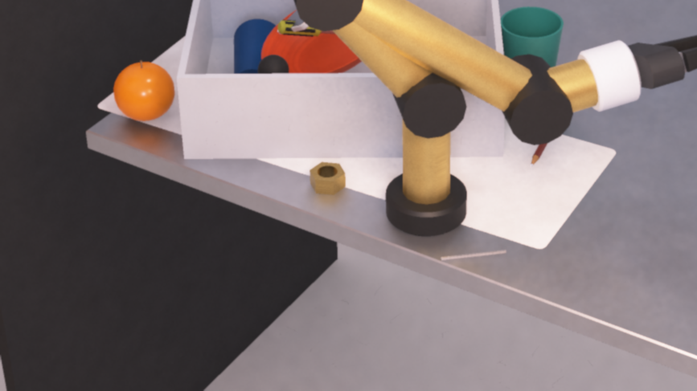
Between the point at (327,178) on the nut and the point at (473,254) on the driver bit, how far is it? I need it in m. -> 0.22 m
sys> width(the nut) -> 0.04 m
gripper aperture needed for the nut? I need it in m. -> 0.04 m
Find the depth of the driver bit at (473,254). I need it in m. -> 1.81 m
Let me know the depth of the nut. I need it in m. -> 1.91 m
